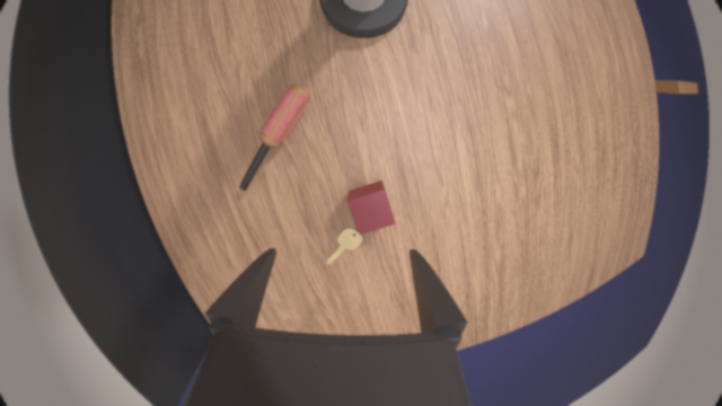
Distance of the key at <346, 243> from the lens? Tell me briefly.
The distance between the lens and the key at <346, 243> is 29.3 centimeters.
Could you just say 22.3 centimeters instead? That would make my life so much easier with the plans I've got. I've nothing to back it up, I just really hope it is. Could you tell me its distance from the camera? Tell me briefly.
The distance from the camera to the key at <346, 243> is 29.3 centimeters.
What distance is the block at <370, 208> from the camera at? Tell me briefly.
The distance between the lens and the block at <370, 208> is 24.2 centimeters.
